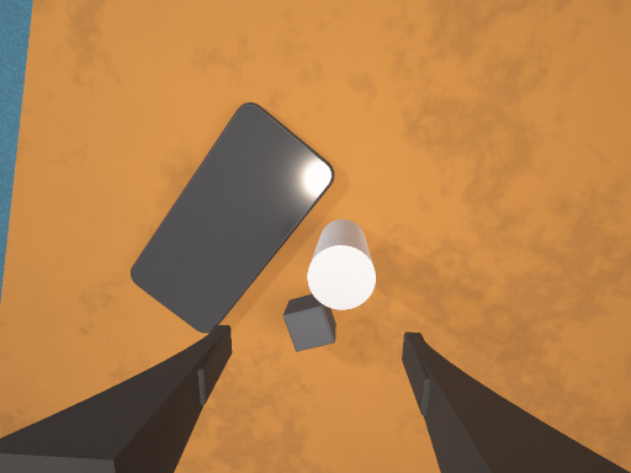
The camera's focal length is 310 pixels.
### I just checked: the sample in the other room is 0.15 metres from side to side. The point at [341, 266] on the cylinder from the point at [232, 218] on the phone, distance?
About 0.095 metres apart.

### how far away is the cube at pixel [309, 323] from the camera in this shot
The depth is 0.191 metres.

